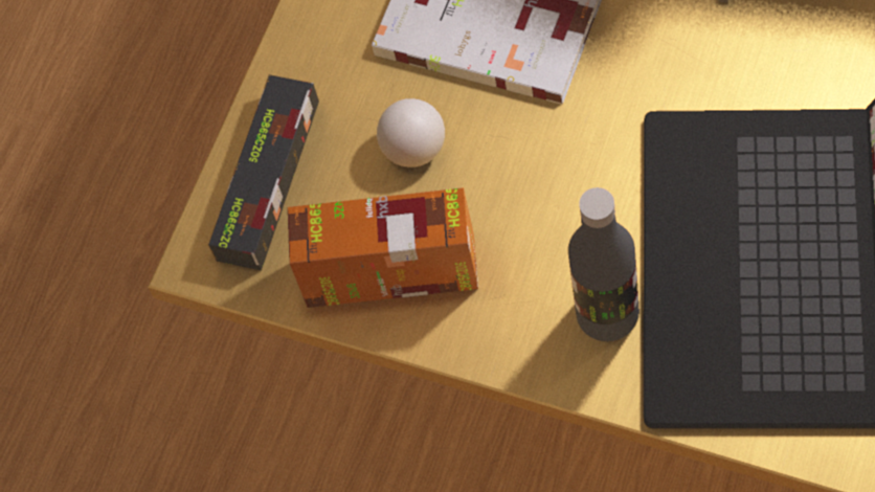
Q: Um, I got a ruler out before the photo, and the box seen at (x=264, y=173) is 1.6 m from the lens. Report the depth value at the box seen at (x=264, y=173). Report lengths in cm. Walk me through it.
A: Depth ≈ 160.0 cm (as stated)
No estimate is needed, so the answer is 160.0 cm.
